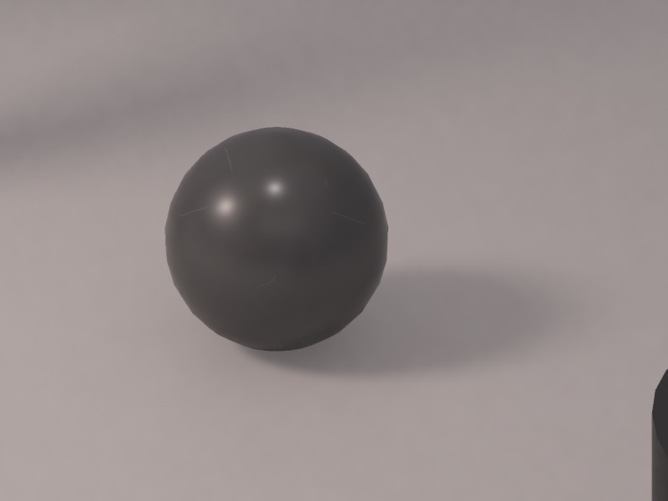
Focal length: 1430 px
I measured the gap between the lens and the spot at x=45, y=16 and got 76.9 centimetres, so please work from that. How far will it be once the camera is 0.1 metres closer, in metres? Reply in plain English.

That comes to 0.669 metres.

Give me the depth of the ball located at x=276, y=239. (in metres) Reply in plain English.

The distance between the lens and the ball located at x=276, y=239 is 0.393 metres.

